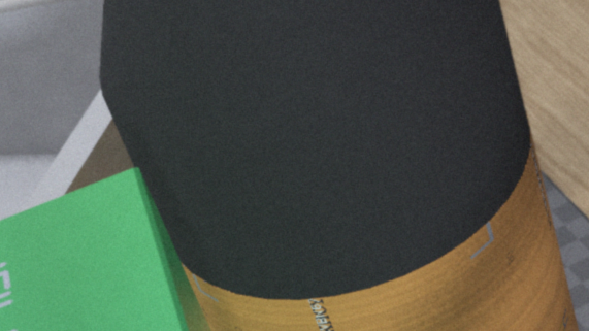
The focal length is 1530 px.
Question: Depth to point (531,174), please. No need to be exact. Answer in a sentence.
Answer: That's 29 cm.

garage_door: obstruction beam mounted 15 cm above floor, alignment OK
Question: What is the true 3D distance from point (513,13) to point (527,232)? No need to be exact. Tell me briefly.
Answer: 145 cm or so.

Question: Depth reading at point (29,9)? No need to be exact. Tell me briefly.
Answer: 57 cm from the camera.

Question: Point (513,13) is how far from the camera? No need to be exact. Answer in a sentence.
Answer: I'd say 172 cm.

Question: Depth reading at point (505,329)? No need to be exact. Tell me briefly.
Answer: 29 cm or so.

